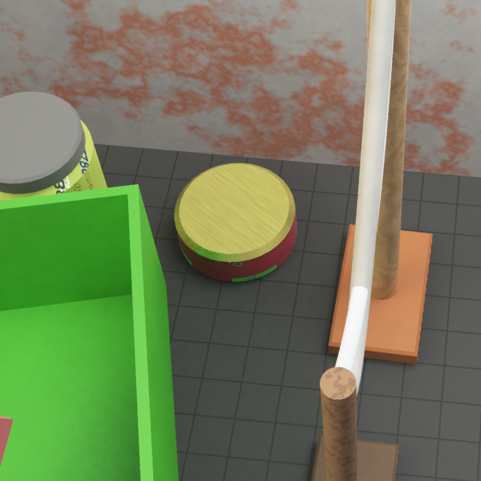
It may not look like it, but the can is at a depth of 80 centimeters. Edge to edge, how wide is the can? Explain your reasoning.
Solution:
Distance ~ 80.0 cm (as stated)
Edge pixels: (177, 234), (295, 210)
Size in pixels = sqrt((295 - 177)**2 + (234 - 210)**2) = 120 px
Focal length ~ 1150 px
Physical size = distance * size in pixels / focal length = 80.0 * 120 / 1150 = 8.3 cm
